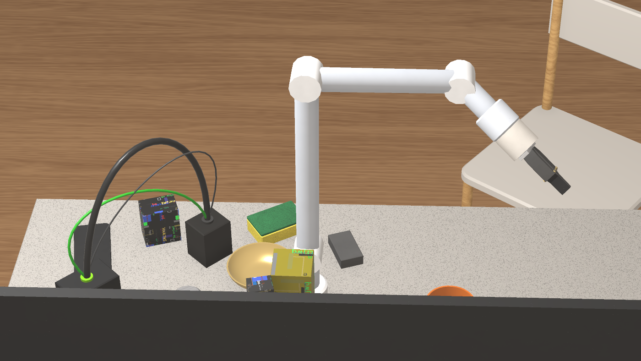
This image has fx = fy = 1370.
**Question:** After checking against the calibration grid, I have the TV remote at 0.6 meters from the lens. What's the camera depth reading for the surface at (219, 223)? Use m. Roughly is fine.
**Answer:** 2.6

